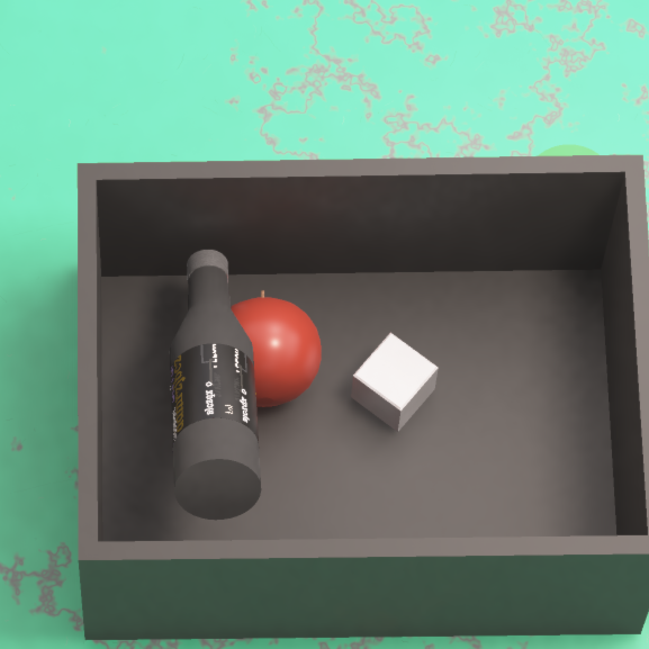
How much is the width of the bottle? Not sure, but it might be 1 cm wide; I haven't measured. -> 6 cm wide.
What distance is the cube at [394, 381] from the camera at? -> Roughly 269 cm from the viewpoint.
